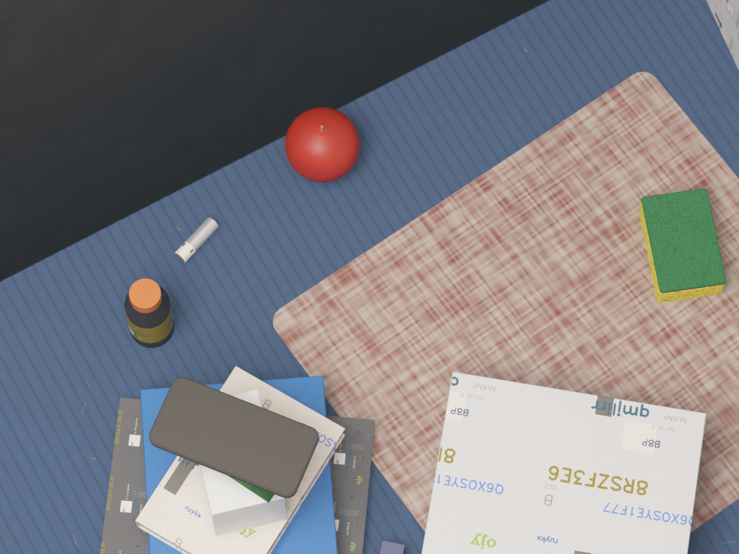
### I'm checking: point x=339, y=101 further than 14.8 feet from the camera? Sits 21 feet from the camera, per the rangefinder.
Yes.

